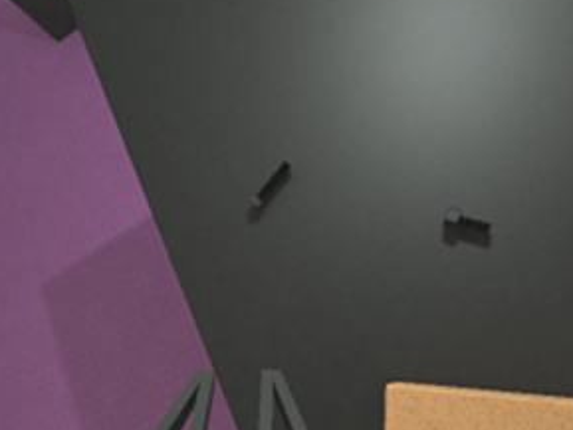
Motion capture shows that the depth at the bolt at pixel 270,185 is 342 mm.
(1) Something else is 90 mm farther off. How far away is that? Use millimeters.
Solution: 432 mm.
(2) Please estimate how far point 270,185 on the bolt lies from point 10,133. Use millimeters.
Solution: 1576 mm.
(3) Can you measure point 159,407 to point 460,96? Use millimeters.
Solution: 1059 mm.
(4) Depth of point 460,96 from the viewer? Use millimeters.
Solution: 331 mm.
